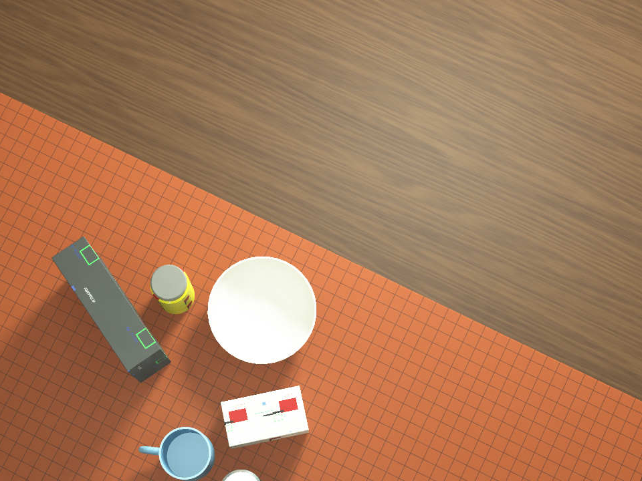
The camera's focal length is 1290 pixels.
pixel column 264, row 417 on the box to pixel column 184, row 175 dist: 104 centimeters
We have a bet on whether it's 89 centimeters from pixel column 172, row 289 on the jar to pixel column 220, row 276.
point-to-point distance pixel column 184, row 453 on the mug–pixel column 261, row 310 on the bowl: 26 centimeters
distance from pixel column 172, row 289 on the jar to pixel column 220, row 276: 11 centimeters
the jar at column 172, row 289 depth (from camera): 198 centimeters
